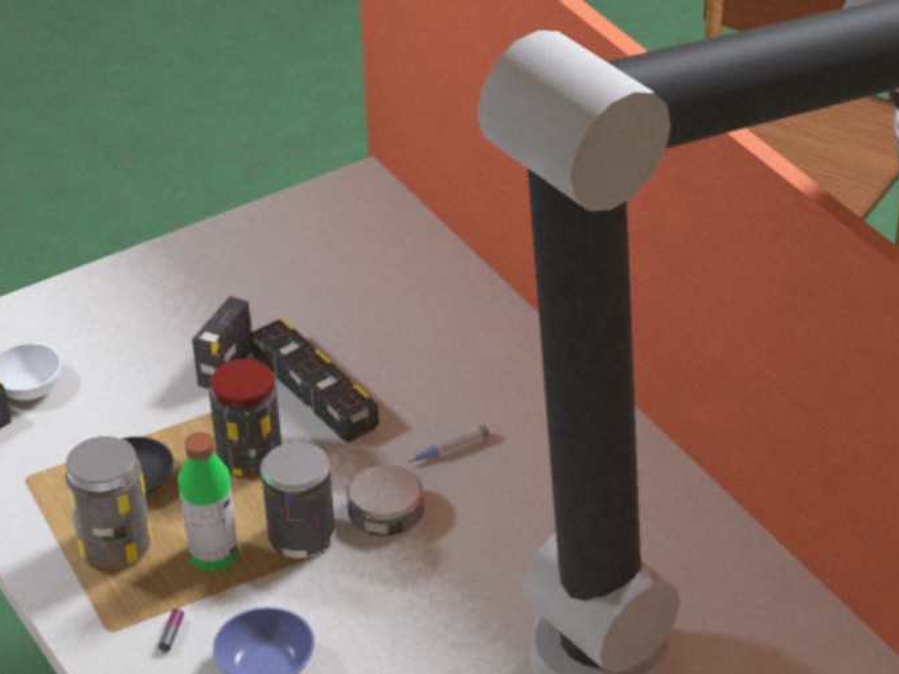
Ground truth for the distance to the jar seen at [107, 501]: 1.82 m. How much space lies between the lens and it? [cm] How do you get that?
Depth ≈ 182.0 cm, as given
There's nothing to calculate: the depth is 182.0 cm.
